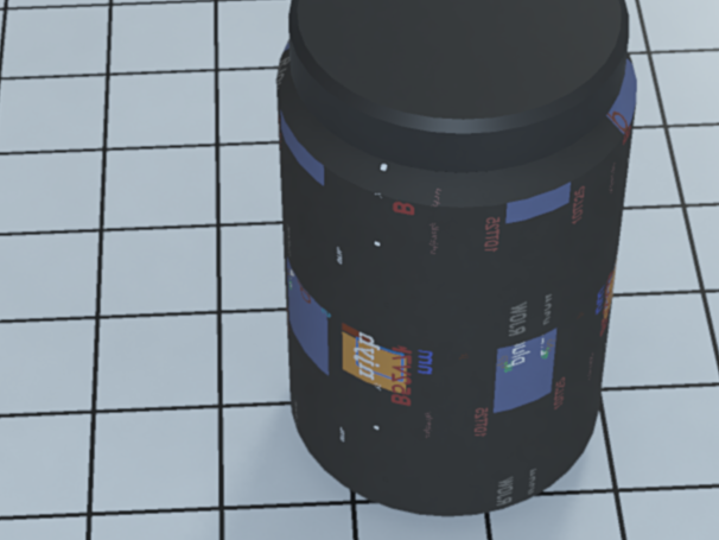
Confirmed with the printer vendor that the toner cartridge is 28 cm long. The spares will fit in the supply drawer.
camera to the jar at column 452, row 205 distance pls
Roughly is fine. Depth: 44 cm.
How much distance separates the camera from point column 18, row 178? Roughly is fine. 61 cm or so.
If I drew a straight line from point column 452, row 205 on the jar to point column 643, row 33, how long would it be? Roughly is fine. That's roughly 23 cm.
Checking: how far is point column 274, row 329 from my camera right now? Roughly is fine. Close to 57 cm.
